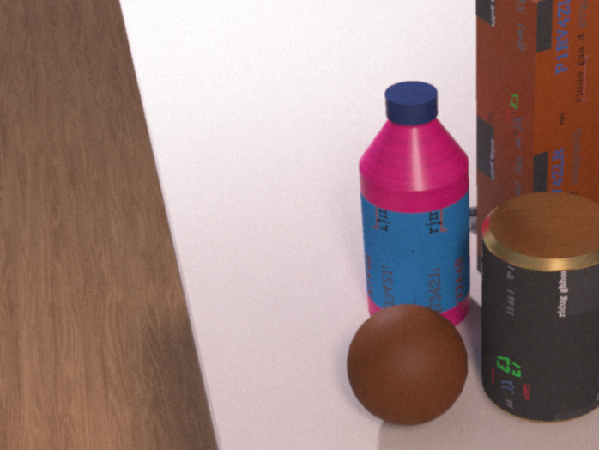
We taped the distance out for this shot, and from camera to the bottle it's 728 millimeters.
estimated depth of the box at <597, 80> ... 727 millimeters
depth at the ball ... 672 millimeters
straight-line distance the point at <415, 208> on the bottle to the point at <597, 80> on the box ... 126 millimeters
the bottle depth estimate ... 728 millimeters
